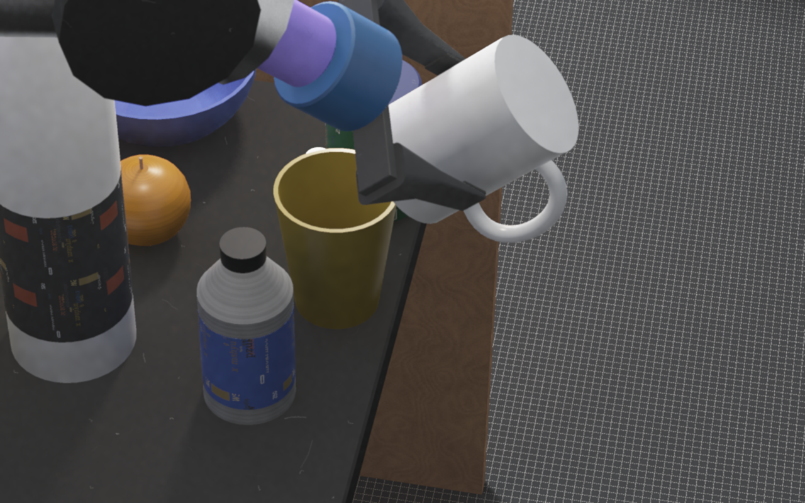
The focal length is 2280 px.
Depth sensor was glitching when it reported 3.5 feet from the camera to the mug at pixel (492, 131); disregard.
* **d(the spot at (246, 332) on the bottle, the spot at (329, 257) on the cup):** 0.3 feet.
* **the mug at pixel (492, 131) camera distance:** 4.1 feet.
